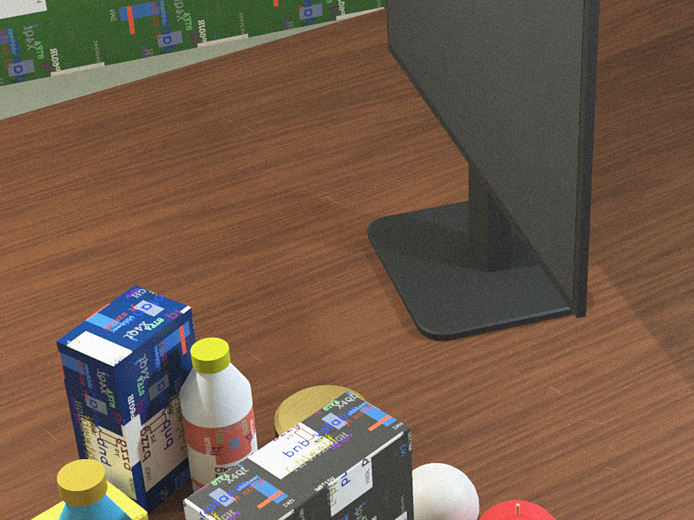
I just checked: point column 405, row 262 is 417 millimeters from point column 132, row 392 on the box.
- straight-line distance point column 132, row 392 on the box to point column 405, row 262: 417 millimeters
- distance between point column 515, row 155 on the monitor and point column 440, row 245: 249 millimeters
